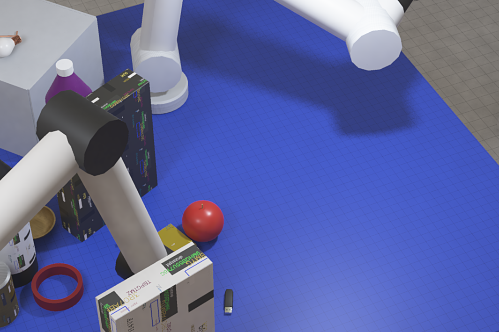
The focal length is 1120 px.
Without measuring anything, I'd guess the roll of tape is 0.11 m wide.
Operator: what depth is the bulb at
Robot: about 2.15 m
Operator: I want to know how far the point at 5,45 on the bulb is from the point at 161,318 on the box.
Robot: about 0.73 m
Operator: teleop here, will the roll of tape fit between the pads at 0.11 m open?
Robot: yes
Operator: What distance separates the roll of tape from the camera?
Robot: about 1.98 m
